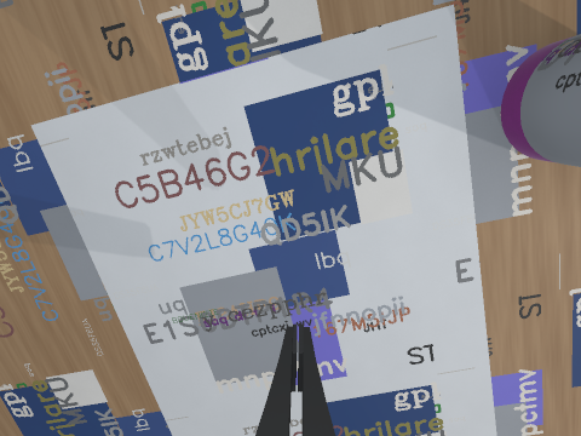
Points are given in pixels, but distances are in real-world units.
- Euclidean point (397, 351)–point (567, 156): 13 cm
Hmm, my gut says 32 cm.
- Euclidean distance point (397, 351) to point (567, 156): 13 cm
